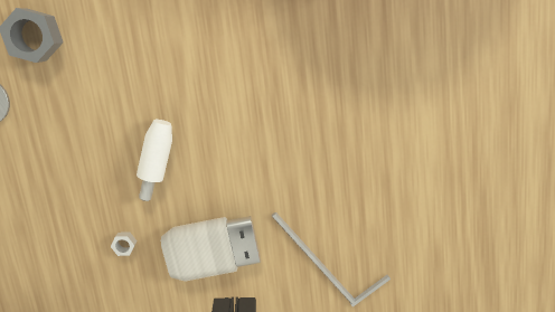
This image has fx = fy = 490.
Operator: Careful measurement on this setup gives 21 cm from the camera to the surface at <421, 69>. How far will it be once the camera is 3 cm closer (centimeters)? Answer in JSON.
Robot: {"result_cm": 18}
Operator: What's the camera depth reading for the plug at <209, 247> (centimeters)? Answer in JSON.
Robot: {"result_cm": 21.7}
